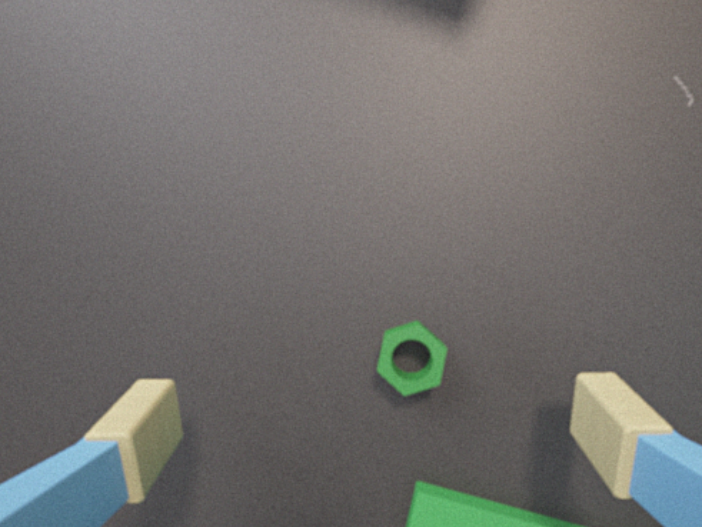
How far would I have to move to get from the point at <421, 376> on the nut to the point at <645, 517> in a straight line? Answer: About 6.9 centimetres.
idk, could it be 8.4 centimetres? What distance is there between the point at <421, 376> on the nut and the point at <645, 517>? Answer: About 6.9 centimetres.
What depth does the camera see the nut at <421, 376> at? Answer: About 11.3 centimetres.
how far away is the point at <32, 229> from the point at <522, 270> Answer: About 14.1 centimetres.
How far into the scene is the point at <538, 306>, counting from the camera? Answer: About 11.6 centimetres.
